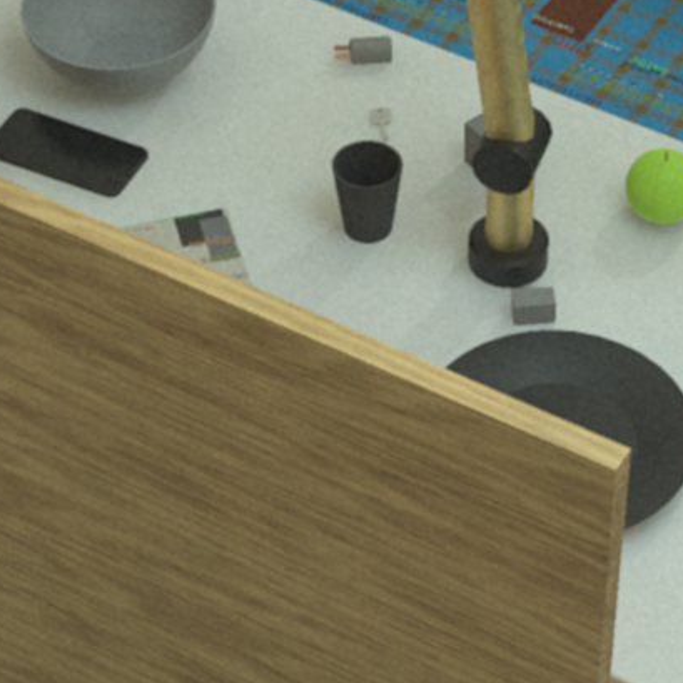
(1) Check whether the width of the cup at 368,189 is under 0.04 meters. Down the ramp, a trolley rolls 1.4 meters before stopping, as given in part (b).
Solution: Nope
